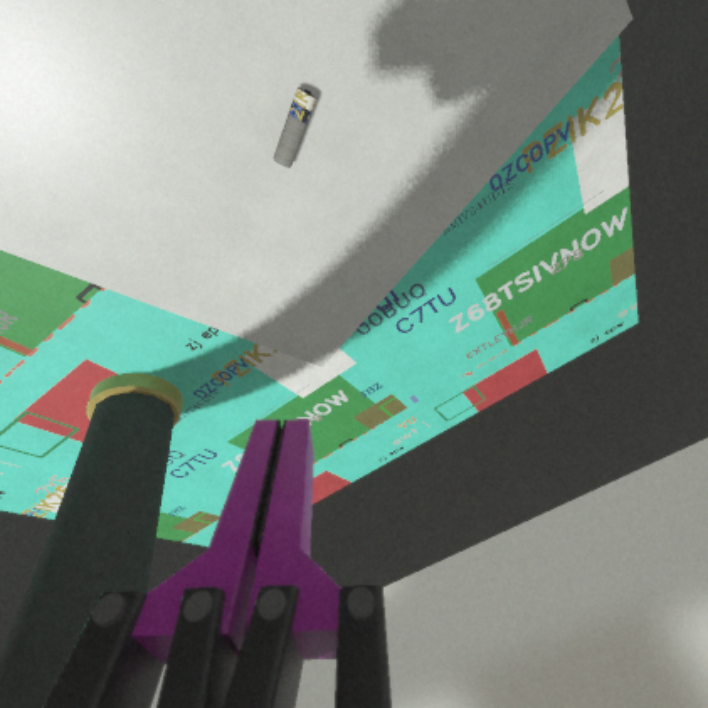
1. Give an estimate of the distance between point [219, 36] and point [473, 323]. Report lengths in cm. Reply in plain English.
Between point [219, 36] and point [473, 323], the distance is 36.8 cm.
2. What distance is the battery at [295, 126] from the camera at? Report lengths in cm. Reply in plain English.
The camera is separated from the battery at [295, 126] by 26.6 cm.
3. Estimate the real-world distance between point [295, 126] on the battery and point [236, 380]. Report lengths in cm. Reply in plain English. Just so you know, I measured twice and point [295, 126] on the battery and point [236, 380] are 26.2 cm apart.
The 3D distance between point [295, 126] on the battery and point [236, 380] comes to 26.2 cm.
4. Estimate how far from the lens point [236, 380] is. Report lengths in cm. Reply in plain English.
The range from the camera to point [236, 380] is 41.7 cm.
